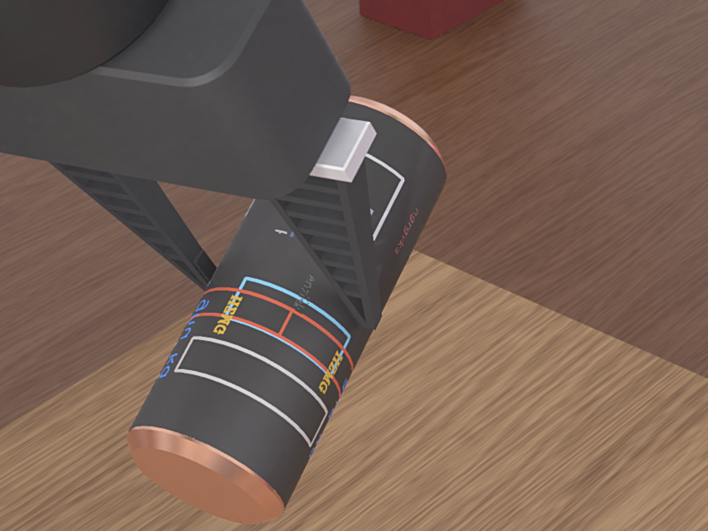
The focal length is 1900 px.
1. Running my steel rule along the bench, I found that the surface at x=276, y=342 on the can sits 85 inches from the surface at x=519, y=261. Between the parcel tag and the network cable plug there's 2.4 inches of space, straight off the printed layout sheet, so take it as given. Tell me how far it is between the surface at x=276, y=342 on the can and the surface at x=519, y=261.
85 inches
